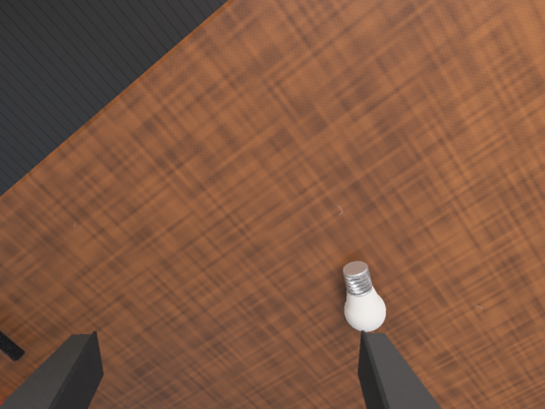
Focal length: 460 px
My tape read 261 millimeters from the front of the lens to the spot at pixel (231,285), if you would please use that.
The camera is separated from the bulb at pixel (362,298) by 243 millimeters.
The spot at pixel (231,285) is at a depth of 261 millimeters.
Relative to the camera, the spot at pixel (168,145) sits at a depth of 227 millimeters.
